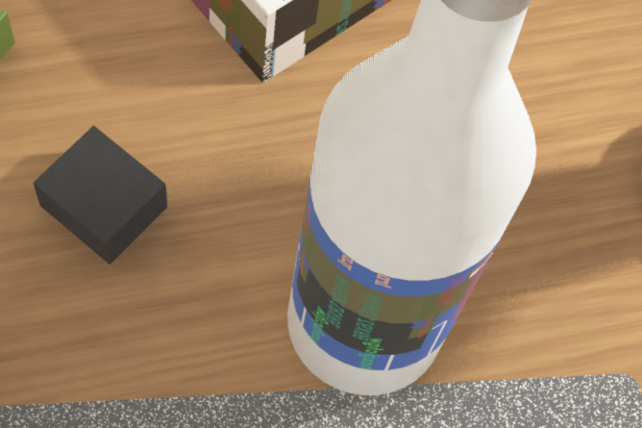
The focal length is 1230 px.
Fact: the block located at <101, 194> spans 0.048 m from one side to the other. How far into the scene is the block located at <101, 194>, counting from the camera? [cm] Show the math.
Actual size = 4.8 cm (given)
Edge pixels: (59, 158), (144, 229)
Size in pixels = sqrt((144 - 59)**2 + (229 - 158)**2) = 111 px
Depth = focal length * actual size / size in pixels = 1230 * 4.8 / 111 = 53.2 cm
